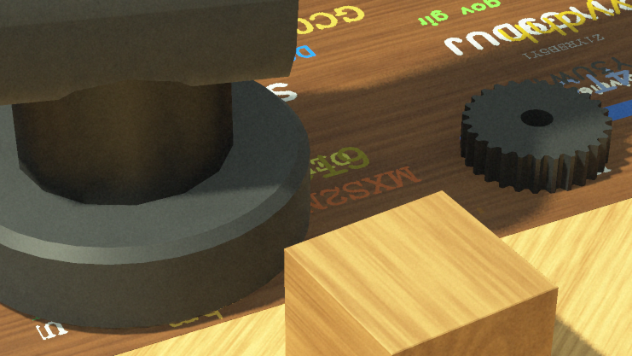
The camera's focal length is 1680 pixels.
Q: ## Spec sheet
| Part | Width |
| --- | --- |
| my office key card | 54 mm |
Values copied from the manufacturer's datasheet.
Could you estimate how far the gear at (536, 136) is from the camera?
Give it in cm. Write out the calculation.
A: Real size: about 5.6 cm
Endpoints: (460, 131), (609, 141)
Size in pixels = sqrt((609 - 460)^2 + (141 - 131)^2) = 149 px
Depth = focal length * real size / size in pixels = 1680 * 5.6 / 149 = 63.1 cm
